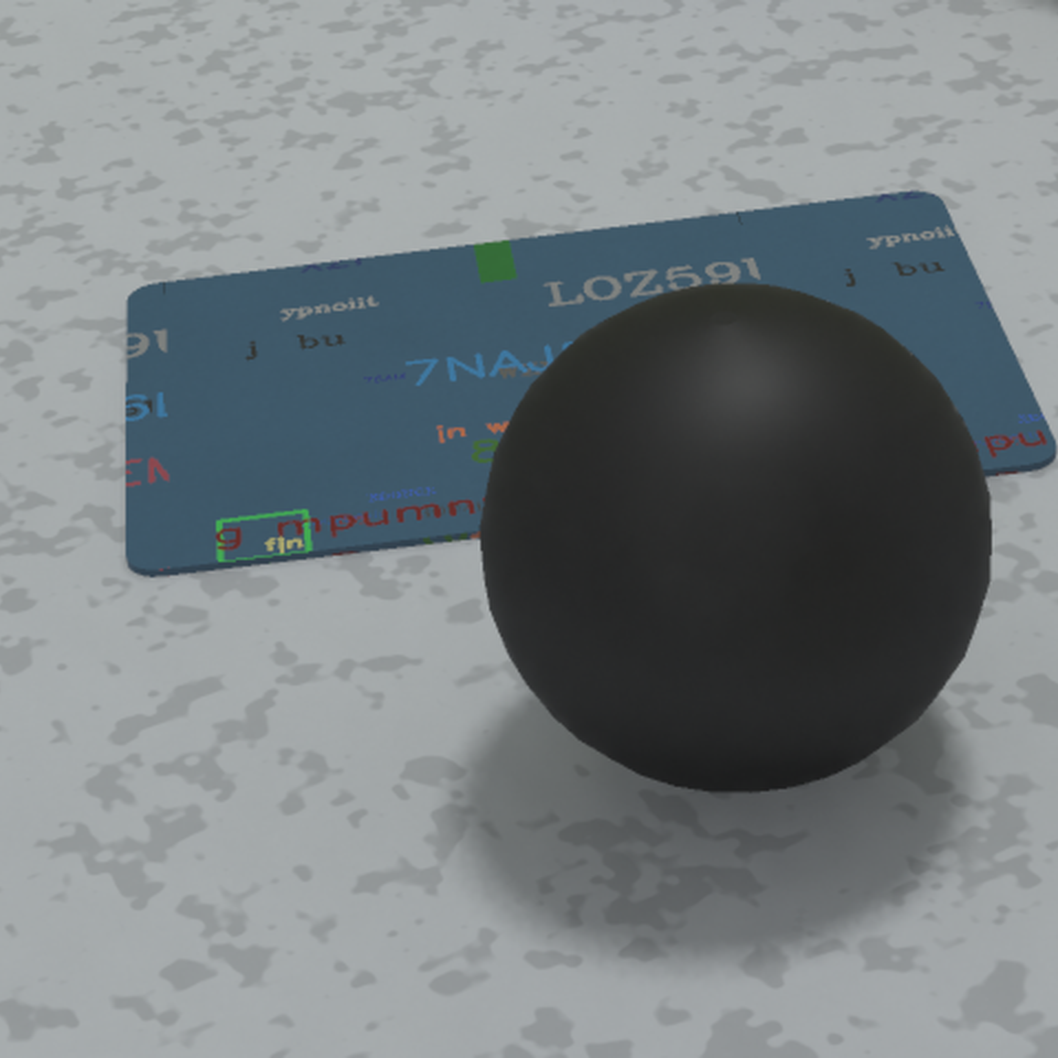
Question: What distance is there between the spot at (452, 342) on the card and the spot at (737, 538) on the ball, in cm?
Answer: 9.1 centimetres

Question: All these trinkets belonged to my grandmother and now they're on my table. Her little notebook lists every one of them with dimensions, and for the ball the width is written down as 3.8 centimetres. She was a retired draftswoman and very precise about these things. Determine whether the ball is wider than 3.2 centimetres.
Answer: Yes

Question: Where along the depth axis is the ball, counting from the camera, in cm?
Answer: 22.2 centimetres

